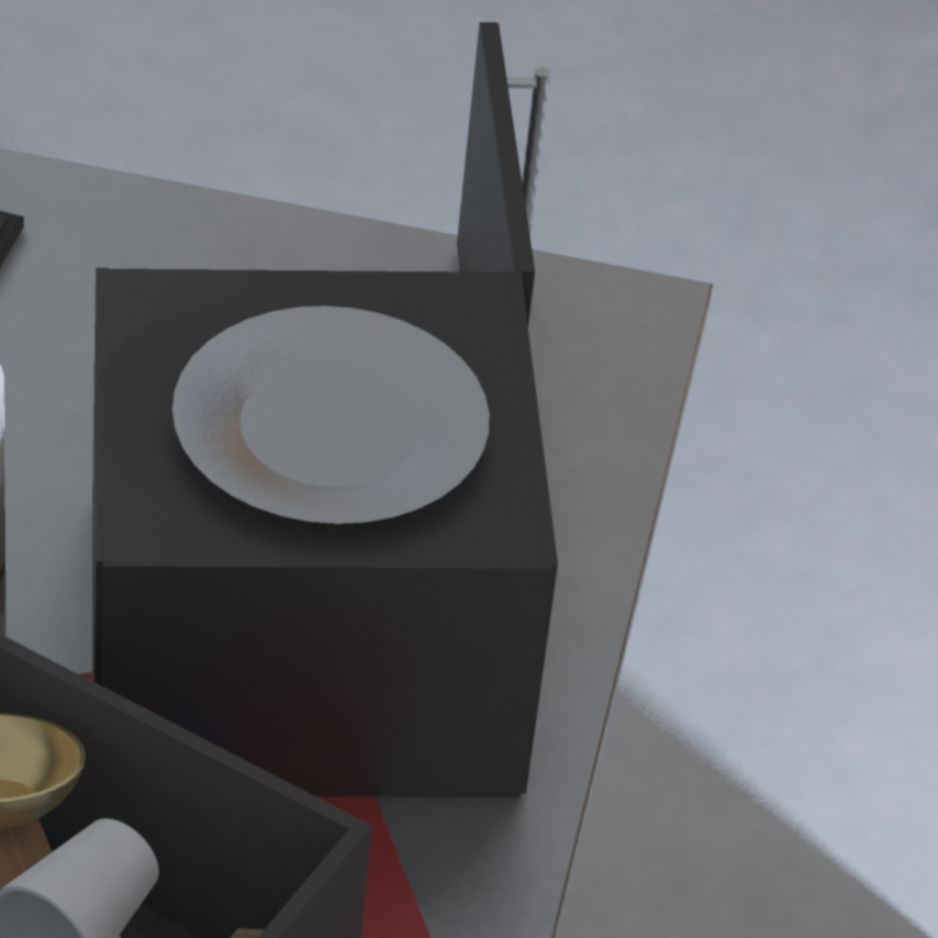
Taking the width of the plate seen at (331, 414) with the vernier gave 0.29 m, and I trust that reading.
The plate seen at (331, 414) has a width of 0.29 m.
